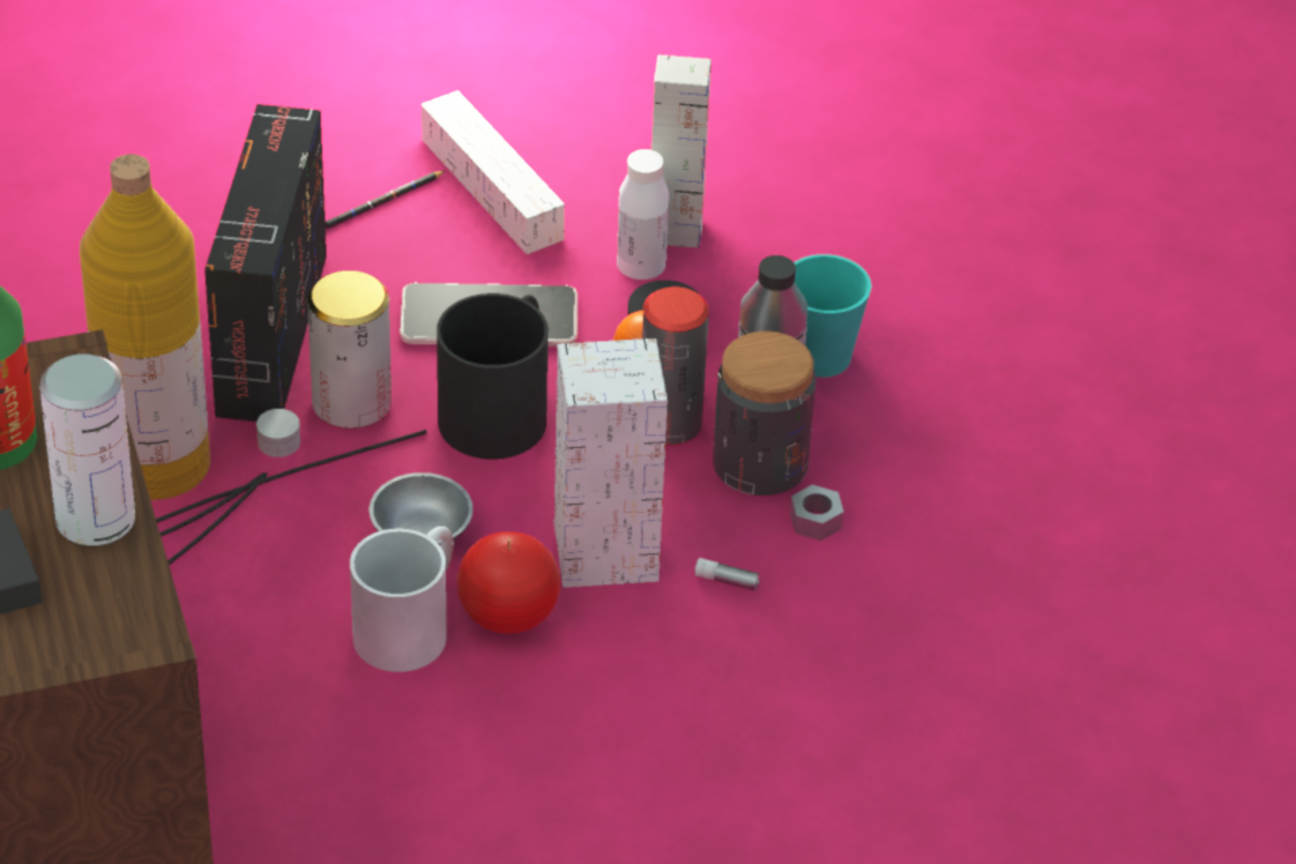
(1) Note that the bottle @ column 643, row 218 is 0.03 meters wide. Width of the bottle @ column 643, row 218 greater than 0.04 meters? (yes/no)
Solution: no
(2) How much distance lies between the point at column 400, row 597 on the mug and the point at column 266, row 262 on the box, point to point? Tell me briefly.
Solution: I get 0.23 meters.
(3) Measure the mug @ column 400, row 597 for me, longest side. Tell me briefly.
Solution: It's 0.08 meters long.
